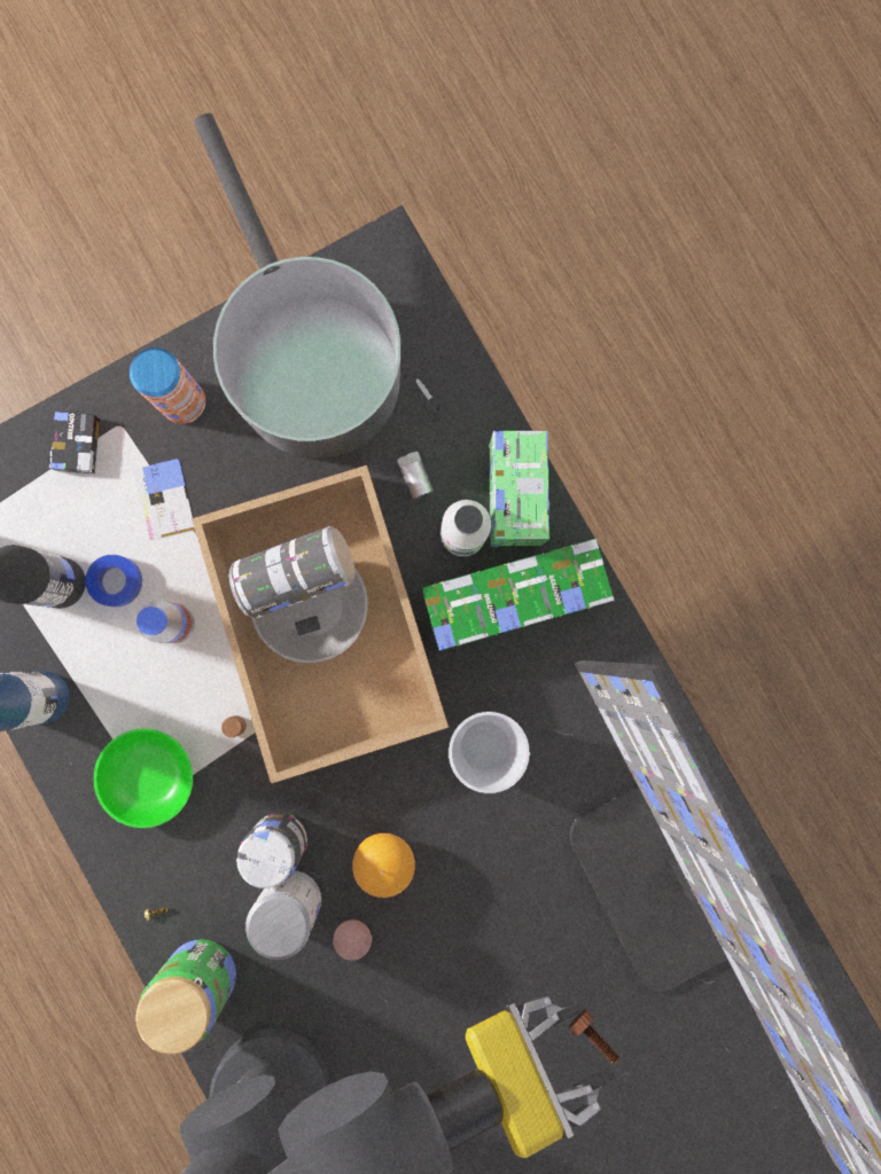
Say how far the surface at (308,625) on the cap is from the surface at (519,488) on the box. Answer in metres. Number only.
0.284
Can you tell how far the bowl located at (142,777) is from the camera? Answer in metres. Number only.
1.169
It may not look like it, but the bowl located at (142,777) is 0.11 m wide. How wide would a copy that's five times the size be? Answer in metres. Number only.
0.55
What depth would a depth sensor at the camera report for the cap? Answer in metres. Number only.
1.191
